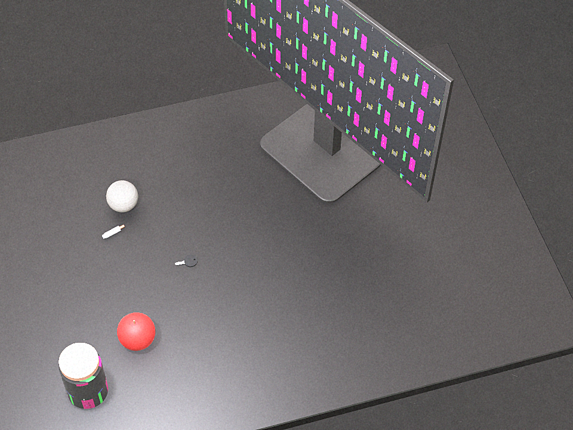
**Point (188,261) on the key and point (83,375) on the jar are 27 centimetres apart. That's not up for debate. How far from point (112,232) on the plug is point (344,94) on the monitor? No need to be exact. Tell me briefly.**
Straight line: 39 centimetres.

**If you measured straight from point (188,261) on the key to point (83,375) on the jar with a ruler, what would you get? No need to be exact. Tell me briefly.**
Using the given value, 27 centimetres.

